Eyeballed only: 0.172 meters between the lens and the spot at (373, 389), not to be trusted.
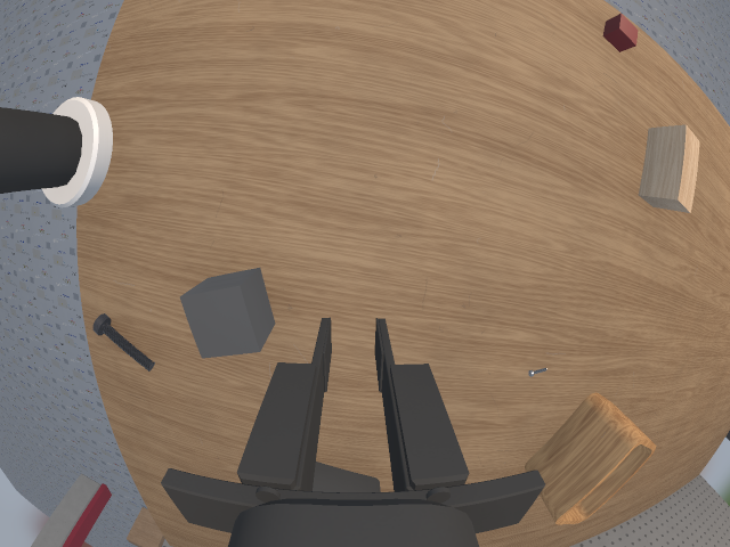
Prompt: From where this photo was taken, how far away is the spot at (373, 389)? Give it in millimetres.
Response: The spot at (373, 389) sits about 225 mm away.

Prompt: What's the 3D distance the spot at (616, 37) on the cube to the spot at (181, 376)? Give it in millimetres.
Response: ~475 mm

